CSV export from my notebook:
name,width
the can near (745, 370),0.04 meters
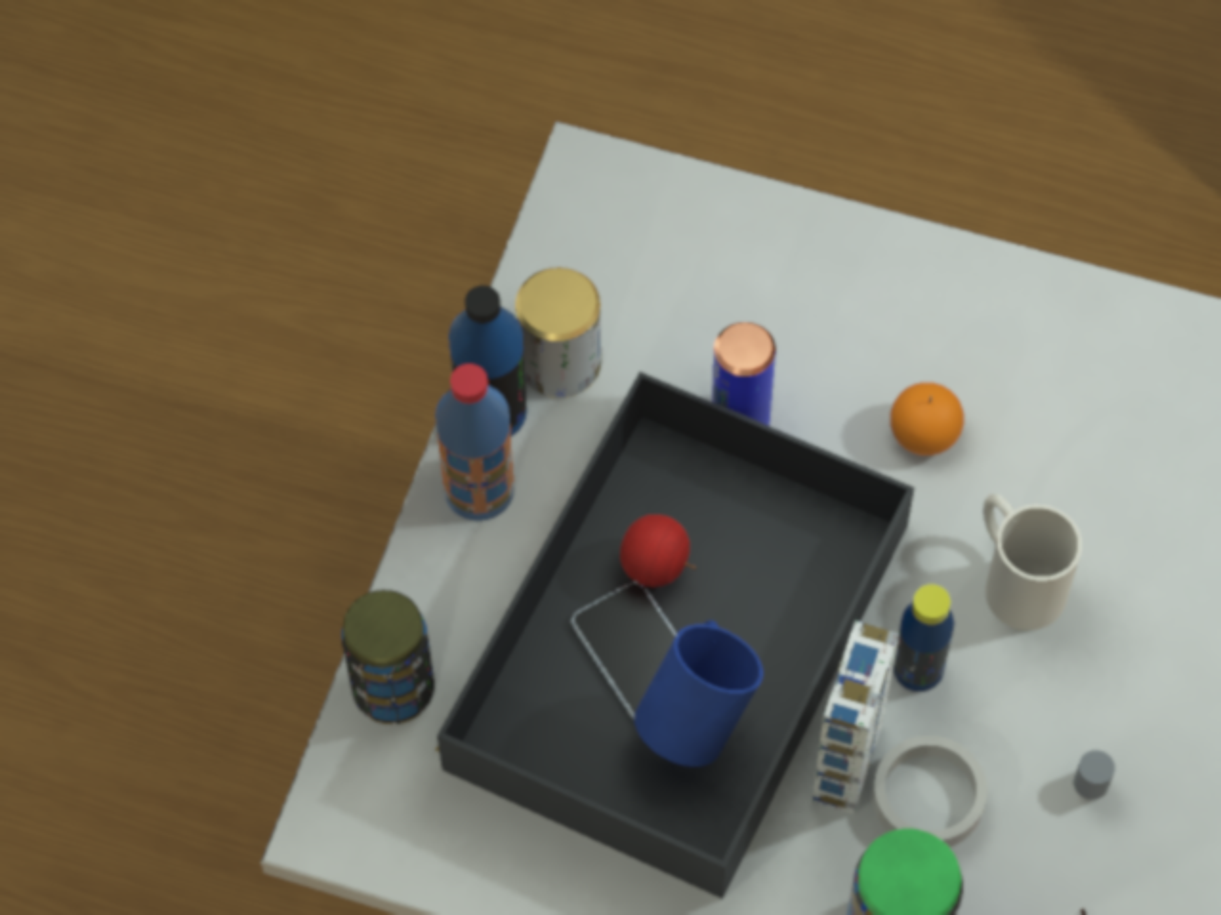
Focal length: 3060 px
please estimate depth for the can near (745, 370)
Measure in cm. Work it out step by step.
Actual size ~ 4.0 cm, as given
Edge pixels: (714, 369), (773, 374)
Size in pixels = sqrt((773 - 714)**2 + (374 - 369)**2) = 59 px
Depth = focal length * actual size / size in pixels = 3060 * 4.0 / 59 = 207.5 cm
